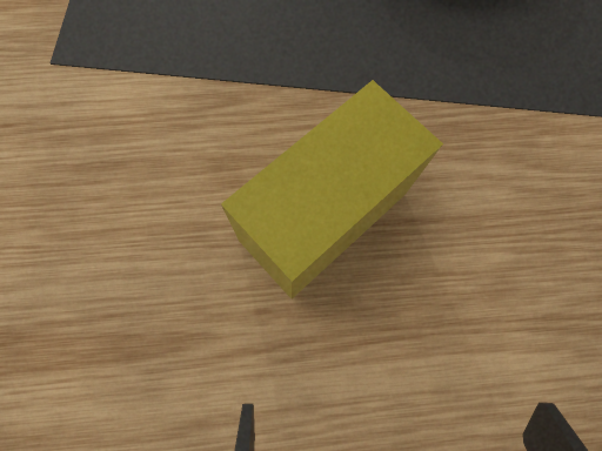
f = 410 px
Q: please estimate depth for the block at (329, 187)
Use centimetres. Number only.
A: 20.7
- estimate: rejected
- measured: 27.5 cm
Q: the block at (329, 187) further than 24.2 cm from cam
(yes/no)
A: yes
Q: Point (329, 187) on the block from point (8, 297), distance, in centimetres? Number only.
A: 28.8
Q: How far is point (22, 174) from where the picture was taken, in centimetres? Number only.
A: 37.9
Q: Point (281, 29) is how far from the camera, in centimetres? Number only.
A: 42.8
